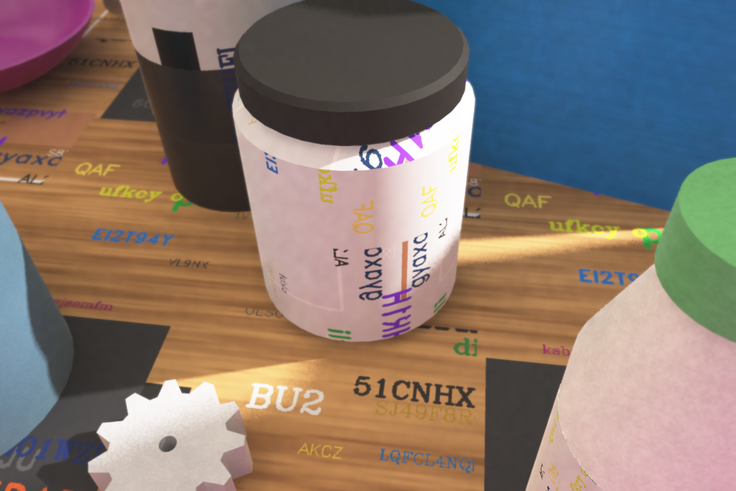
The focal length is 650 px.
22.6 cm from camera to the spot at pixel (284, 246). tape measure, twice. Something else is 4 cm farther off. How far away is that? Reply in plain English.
Going by the figure you gave, it's 26.6 cm.
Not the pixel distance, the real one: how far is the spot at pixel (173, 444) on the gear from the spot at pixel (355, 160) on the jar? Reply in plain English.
It comes to 11 cm.
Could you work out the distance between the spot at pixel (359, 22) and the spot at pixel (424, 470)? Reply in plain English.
15.1 cm
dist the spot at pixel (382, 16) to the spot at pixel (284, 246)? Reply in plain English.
I get 8.4 cm.
